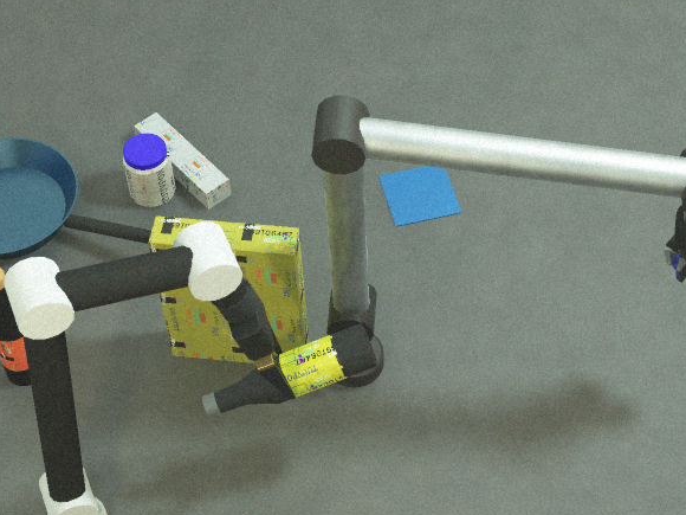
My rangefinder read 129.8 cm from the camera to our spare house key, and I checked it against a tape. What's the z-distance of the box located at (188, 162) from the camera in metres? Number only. 2.47
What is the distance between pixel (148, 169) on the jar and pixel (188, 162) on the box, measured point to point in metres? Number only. 0.09
